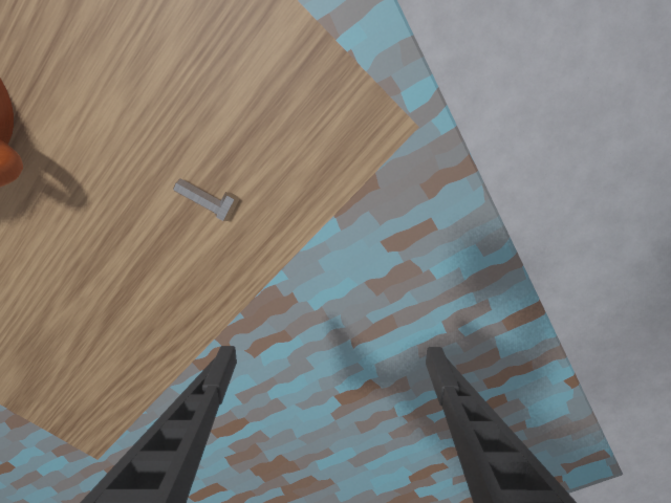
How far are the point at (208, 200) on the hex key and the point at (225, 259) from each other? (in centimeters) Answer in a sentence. Taking depth into account, the point at (208, 200) on the hex key and the point at (225, 259) are 4.6 cm apart.
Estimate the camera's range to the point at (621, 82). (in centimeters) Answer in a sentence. Seen from the camera, the point at (621, 82) lies at a depth of 105.7 cm.
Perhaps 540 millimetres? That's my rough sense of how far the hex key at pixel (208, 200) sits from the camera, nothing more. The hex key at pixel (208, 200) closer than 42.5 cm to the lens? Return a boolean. true
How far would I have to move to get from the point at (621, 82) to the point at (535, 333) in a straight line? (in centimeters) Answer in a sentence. The straight-line distance between the point at (621, 82) and the point at (535, 333) is 112.9 cm.
